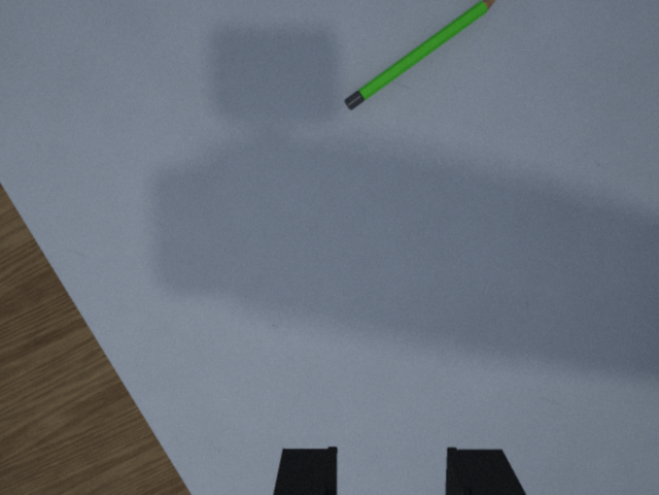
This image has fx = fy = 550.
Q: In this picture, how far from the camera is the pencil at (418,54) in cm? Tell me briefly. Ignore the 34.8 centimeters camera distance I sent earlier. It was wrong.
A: About 34.4 centimeters.
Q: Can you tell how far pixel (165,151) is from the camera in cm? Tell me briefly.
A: Looks like 36.7 centimeters.
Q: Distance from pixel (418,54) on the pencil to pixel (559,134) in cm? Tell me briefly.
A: ~10.7 centimeters
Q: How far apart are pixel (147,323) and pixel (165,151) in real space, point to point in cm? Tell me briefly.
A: Looks like 12 centimeters.
